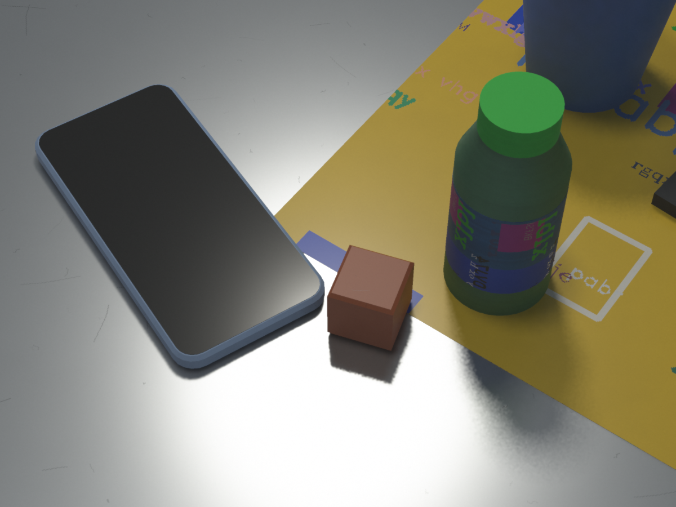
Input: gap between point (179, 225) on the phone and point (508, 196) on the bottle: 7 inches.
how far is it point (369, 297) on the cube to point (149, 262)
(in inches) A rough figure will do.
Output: Around 5 inches
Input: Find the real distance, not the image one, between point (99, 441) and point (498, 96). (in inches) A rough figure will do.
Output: Around 9 inches
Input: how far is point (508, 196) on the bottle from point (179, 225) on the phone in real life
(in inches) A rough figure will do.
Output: 7 inches
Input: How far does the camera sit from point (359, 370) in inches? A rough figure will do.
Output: Around 26 inches
